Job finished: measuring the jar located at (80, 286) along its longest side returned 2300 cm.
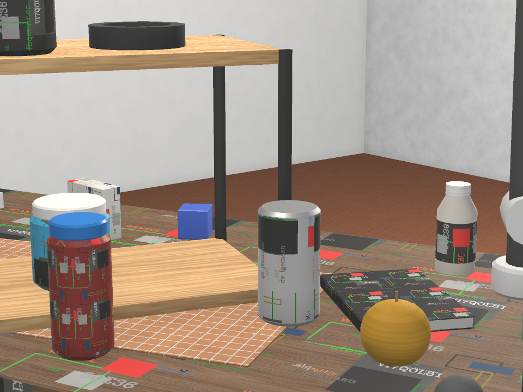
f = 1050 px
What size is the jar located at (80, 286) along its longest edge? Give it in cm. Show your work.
2300 cm can't be right, so I'll go by the picture.
Distance from the camera ~ 99.9 cm
Edge pixels: (77, 212), (83, 360)
Apparent span = sqrt((83 - 77)**2 + (360 - 212)**2) = 148 px
Physical span = distance from the camera * apparent span / focal length = 99.9 * 148 / 1050 = 14.1 cm
